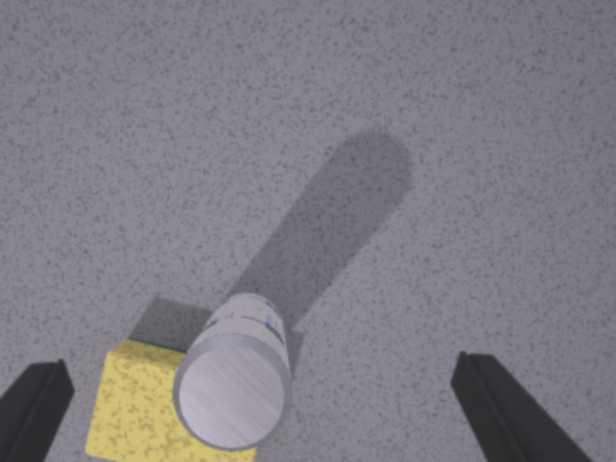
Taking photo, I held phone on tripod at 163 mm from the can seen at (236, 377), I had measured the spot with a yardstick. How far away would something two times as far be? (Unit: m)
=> 0.326 m
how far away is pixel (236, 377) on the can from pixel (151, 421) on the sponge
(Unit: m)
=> 0.117 m
